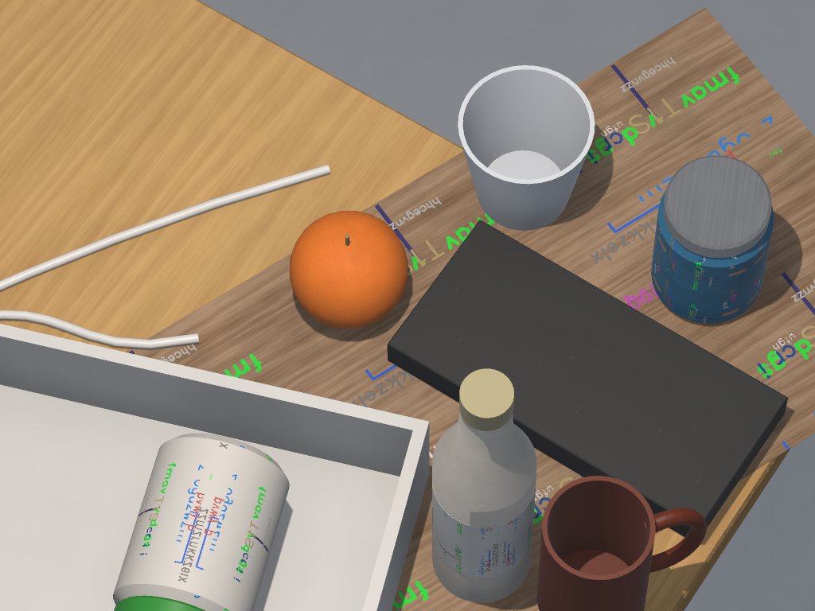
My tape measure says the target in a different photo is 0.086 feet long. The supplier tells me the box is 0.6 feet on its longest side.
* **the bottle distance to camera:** 5.2 feet
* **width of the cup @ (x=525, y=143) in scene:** 0.2 feet
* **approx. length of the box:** 0.6 feet
